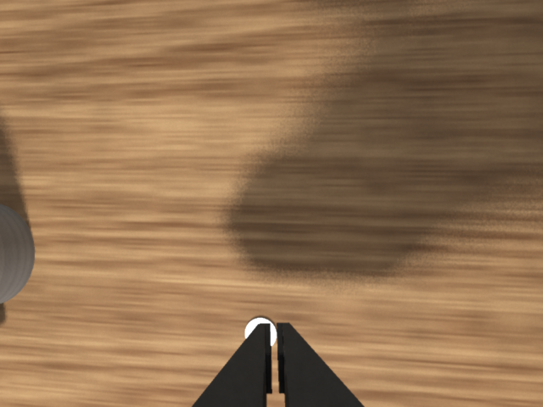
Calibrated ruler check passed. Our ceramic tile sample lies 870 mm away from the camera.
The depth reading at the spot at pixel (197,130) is 190 mm.
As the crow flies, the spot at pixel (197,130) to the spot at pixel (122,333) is 140 mm.
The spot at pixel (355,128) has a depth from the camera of 179 mm.
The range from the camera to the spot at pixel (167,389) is 187 mm.
